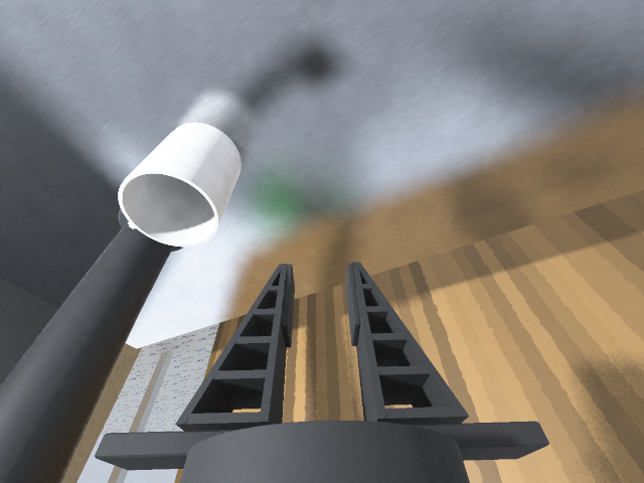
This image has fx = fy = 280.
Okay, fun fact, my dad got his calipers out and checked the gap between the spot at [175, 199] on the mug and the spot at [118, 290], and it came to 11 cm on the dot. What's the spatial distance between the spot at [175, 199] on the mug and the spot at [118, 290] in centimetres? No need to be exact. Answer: 11
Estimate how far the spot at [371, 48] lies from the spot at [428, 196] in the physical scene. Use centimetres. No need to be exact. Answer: 19
